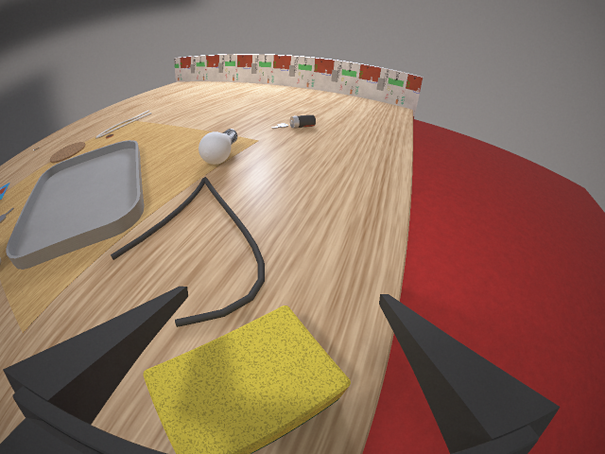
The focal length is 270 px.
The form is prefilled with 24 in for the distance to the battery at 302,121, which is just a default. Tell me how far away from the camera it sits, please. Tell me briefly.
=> The z-distance from the camera to the battery at 302,121 is 20.9 in.
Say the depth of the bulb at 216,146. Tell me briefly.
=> The range from the camera to the bulb at 216,146 is 14.4 in.
